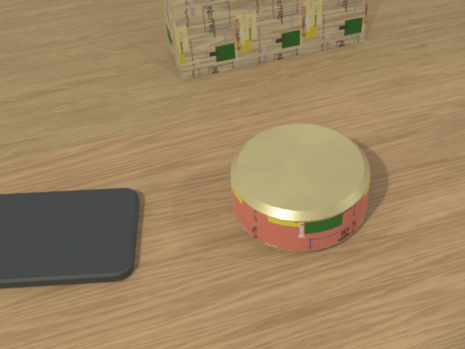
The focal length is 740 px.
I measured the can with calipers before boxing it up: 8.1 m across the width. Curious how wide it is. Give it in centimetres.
That 8.1 m doesn't fit this picture. I'd estimate 8.1 cm.

